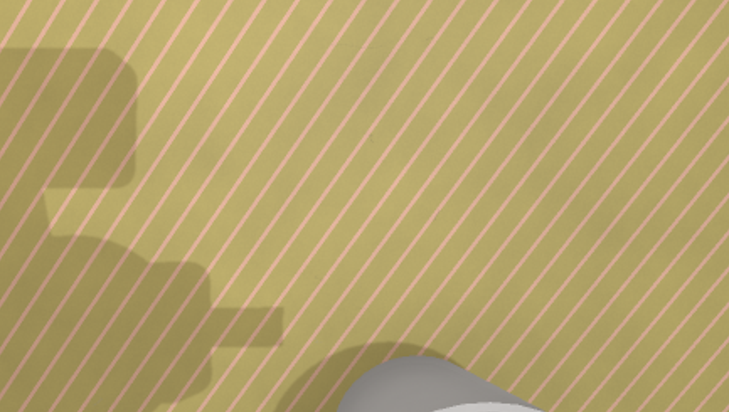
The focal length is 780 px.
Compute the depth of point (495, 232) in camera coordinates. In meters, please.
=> 0.296
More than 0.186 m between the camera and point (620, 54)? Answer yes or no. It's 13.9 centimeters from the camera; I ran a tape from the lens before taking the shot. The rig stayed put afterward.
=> No
